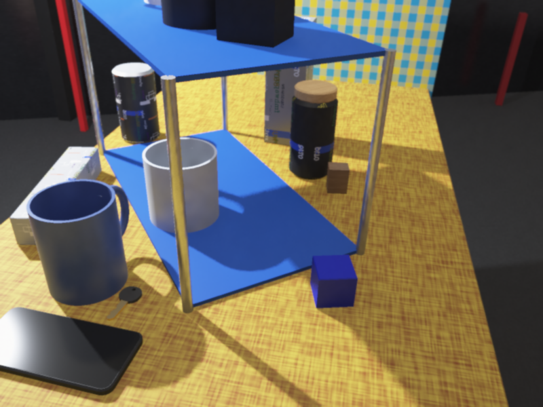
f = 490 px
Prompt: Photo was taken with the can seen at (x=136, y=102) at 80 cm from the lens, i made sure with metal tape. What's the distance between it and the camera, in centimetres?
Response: 80

